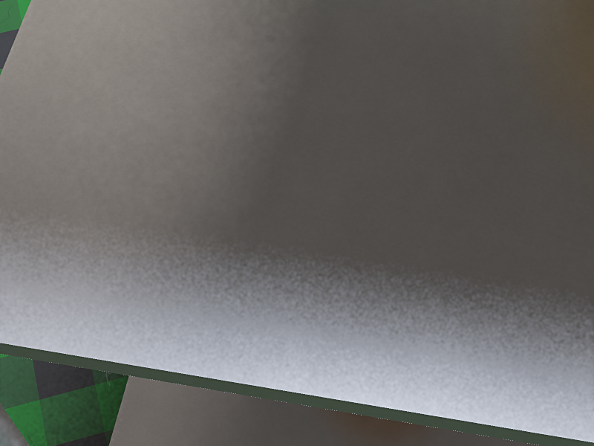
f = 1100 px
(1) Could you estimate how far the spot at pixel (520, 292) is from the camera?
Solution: 218 mm
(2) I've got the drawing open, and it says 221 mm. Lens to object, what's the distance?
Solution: 221 mm
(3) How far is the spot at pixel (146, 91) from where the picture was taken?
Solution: 250 mm
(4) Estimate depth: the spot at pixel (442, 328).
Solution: 217 mm
